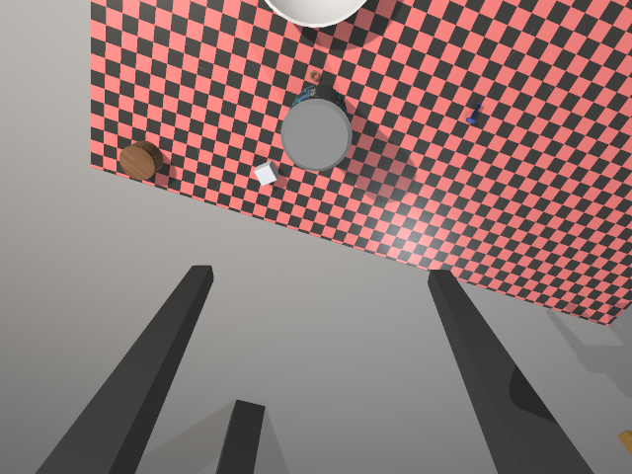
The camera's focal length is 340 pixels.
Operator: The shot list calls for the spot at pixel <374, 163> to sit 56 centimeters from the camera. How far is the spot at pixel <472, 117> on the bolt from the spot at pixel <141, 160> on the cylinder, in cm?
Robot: Around 40.7 centimetres.
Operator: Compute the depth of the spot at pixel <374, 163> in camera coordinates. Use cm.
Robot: Around 44.6 centimetres.
